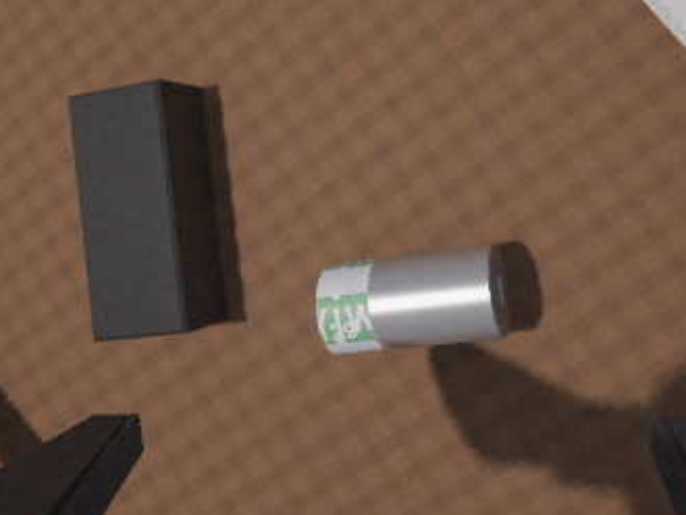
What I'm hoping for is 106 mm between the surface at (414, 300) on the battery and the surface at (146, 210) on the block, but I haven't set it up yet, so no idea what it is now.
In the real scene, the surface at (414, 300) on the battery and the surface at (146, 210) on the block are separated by 87 mm, point to point.
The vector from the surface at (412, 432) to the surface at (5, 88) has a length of 187 mm.
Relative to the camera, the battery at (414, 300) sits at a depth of 199 mm.
